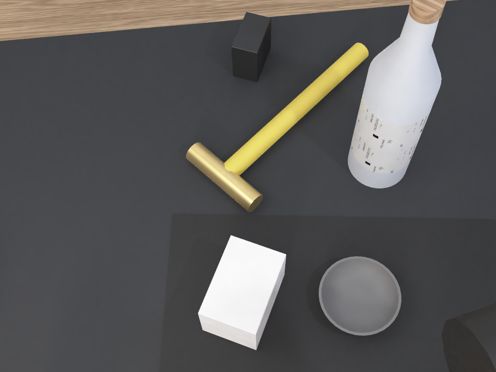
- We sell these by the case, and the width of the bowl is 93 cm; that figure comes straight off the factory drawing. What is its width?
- Roughly 93 millimeters. The 93 cm figure must have the wrong number or unit.
